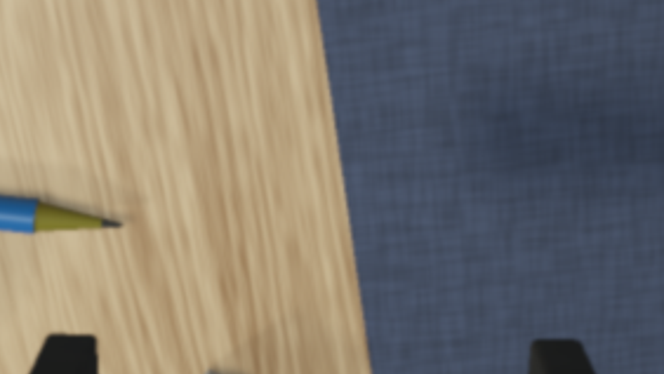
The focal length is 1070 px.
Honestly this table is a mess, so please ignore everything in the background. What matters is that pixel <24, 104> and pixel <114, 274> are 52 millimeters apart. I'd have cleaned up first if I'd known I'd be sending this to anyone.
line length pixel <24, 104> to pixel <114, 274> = 52 millimeters.
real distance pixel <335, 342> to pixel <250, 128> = 67 millimeters.
